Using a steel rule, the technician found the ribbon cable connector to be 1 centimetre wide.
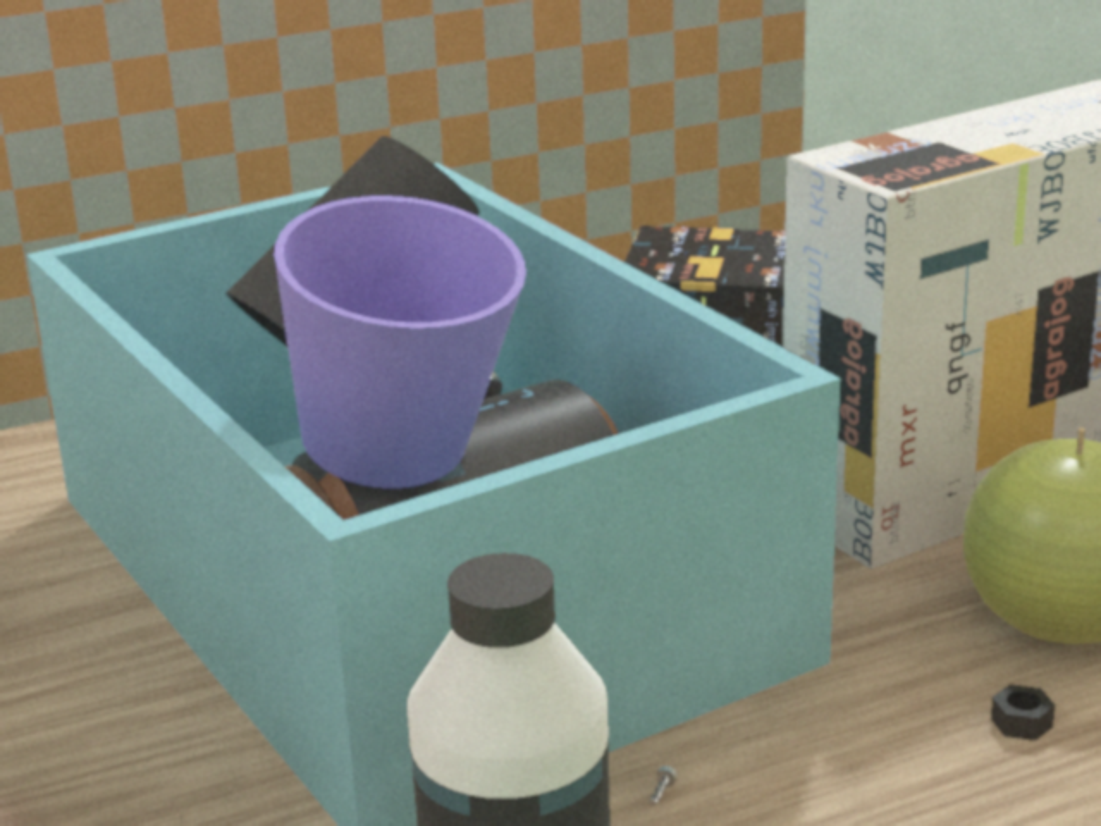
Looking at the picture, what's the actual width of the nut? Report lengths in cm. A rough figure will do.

2

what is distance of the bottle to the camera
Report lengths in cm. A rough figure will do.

53

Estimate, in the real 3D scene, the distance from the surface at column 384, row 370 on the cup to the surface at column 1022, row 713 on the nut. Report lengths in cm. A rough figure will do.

26

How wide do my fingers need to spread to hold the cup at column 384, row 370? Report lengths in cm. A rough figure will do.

8

